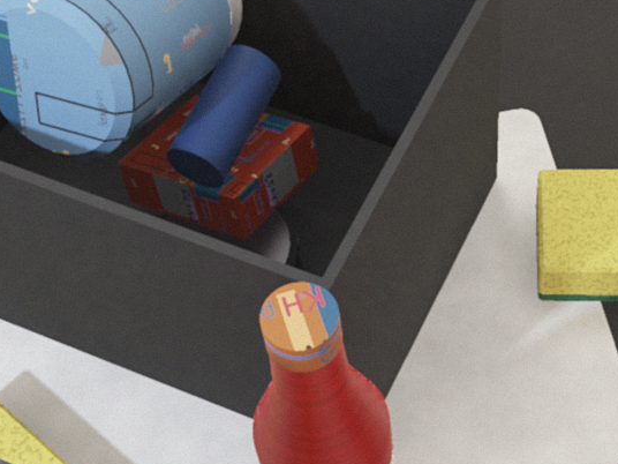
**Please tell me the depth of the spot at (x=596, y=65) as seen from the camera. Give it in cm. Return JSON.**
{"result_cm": 89.7}

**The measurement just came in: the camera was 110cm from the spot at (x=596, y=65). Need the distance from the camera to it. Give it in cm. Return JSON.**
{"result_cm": 110}

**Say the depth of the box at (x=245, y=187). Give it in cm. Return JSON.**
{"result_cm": 94.3}

